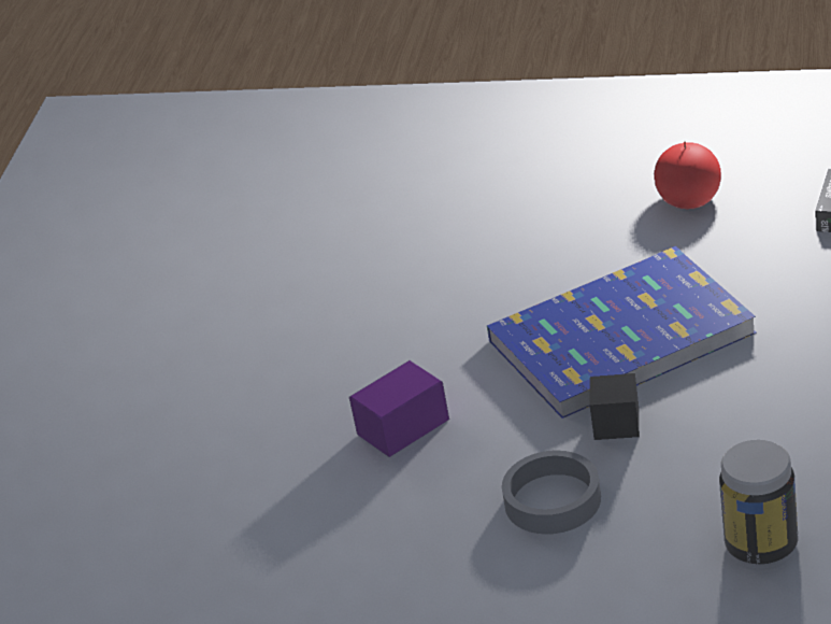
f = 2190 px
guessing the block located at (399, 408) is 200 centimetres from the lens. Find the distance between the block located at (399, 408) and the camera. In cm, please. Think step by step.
True size ≈ 7.0 cm
Edges: (381, 377), (418, 438)
Apparent size = sqrt((418 - 381)^2 + (438 - 377)^2) = 71 px
Distance from the camera = focal length * true size / apparent size = 2190 * 7.0 / 71 = 215.9 cm
